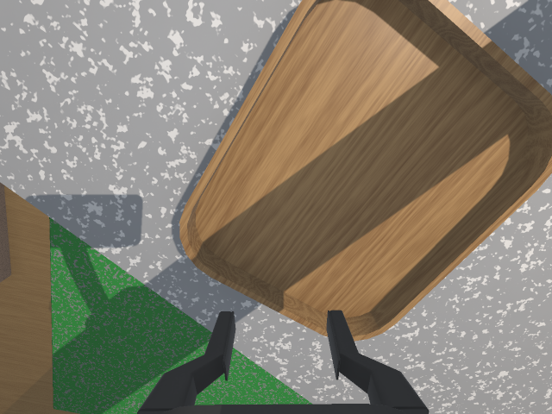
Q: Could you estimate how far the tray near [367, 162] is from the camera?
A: It's 19.8 cm away.
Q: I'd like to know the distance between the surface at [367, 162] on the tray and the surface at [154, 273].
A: I get 19.3 cm.
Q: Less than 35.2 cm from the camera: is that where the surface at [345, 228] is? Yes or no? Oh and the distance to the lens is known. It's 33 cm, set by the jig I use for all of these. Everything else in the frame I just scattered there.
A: Yes.
